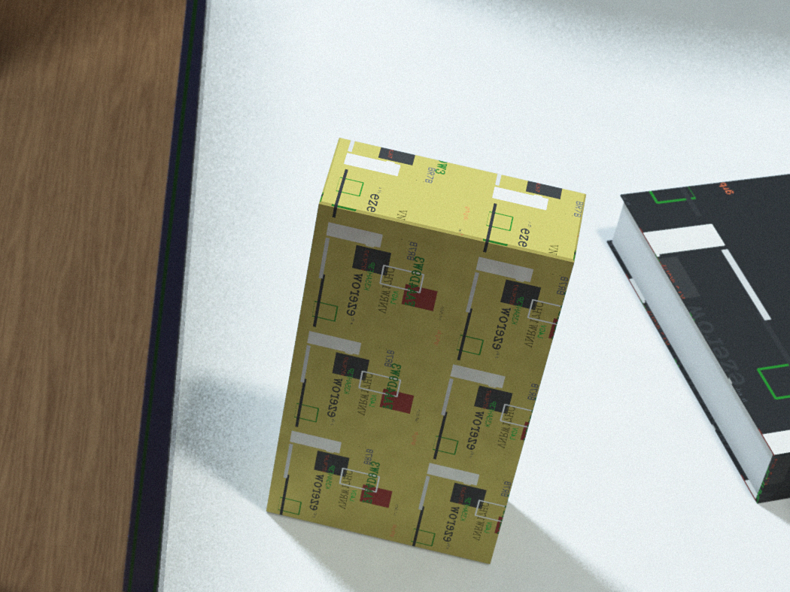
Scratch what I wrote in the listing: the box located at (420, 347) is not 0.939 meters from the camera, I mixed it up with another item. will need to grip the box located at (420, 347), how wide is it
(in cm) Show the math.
Depth ≈ 87.8 cm
Endpoints: (298, 323), (541, 379)
Apparent size = √((541 - 298)² + (379 - 323)²) = 249 px
Focal length ≈ 2310 px
Real size = depth × apparent size / focal length = 87.8 × 249 / 2310 = 9.5 cm
